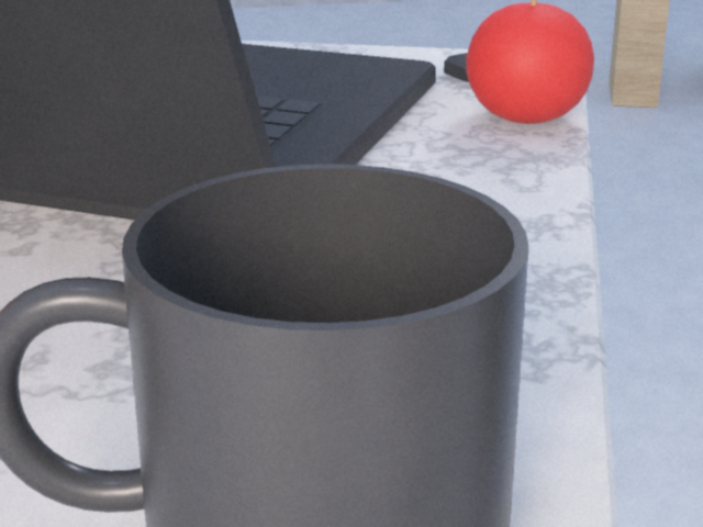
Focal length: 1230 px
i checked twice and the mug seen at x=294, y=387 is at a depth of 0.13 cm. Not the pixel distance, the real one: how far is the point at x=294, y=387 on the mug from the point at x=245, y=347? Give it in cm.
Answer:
1.2 cm
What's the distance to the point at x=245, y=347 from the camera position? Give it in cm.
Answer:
23.2 cm
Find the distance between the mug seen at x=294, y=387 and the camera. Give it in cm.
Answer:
Roughly 23.3 cm. The 0.13 cm figure must have the wrong number or unit.
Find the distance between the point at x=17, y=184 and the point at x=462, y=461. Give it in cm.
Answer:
30.5 cm
